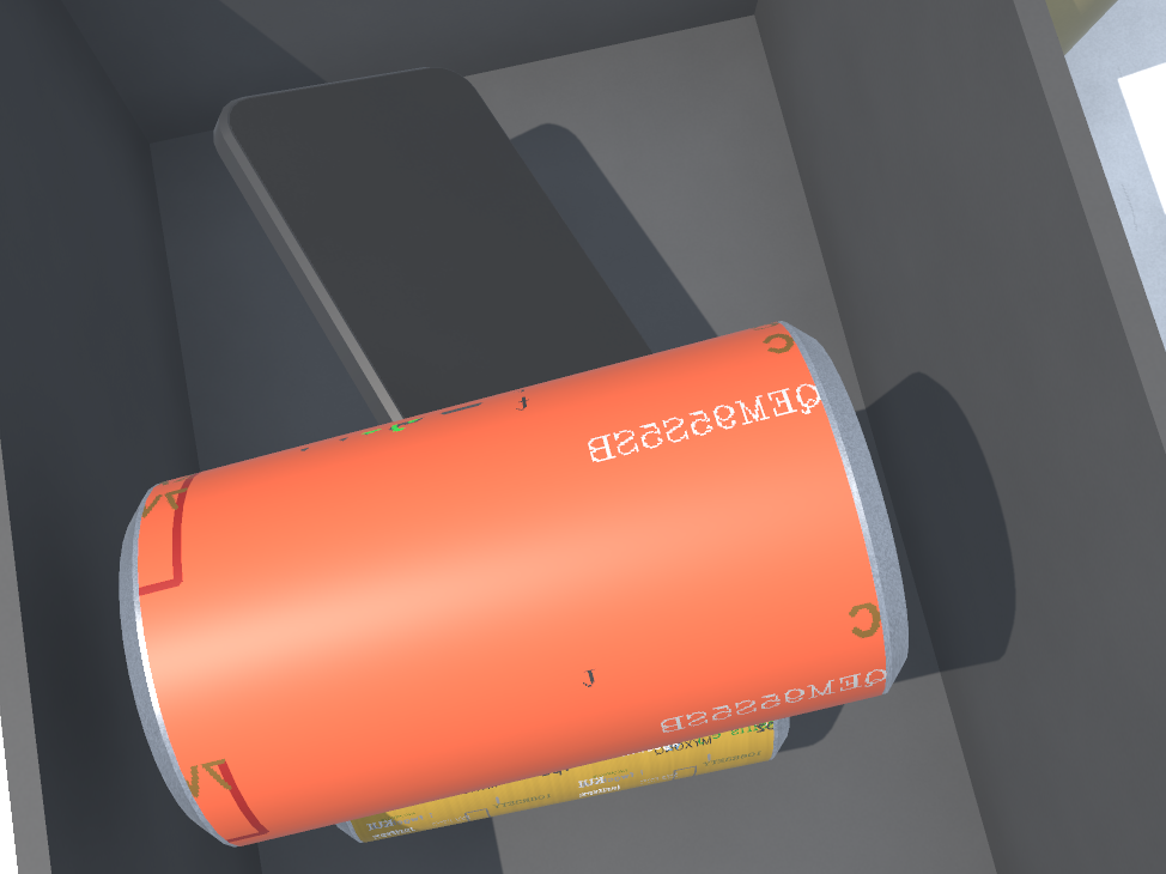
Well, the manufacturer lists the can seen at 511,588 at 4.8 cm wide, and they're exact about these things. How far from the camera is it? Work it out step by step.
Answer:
Actual size ≈ 4.8 cm (your figure)
Edge pixels: (463, 404), (550, 772)
Size in the image = √((550 − 463)² + (772 − 404)²) = 378 px
Focal length ≈ 1460 px
Depth = focal length × actual size / size in the image = 1460 × 4.8 / 378 = 18.5 cm
